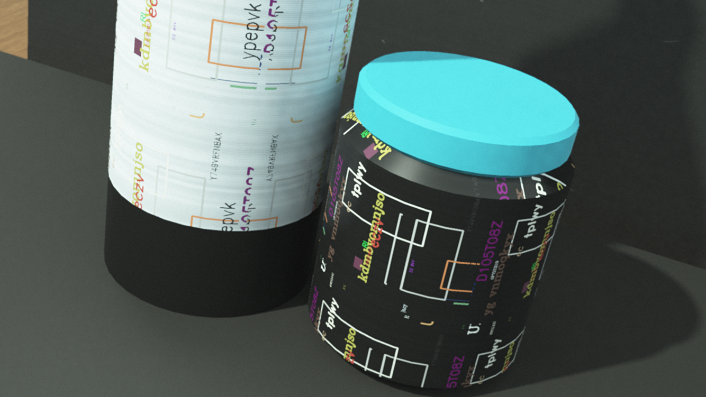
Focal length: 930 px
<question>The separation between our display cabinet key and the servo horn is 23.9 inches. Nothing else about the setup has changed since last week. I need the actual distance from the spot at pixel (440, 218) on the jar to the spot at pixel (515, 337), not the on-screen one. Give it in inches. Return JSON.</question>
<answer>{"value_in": 2.7}</answer>
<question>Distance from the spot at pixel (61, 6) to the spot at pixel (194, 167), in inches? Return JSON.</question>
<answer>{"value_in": 12.7}</answer>
